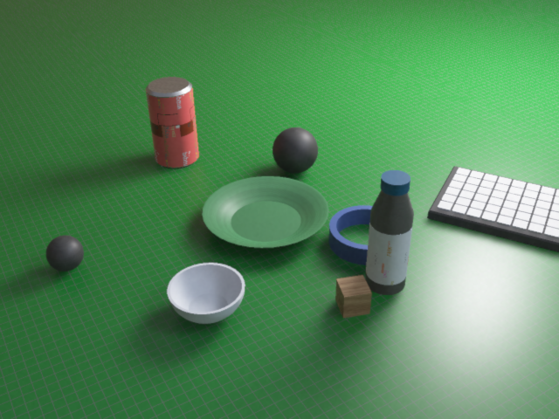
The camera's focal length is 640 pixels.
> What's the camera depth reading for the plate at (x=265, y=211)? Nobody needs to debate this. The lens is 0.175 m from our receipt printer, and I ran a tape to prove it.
0.856 m
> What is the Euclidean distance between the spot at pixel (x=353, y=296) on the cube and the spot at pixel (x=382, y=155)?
0.361 m
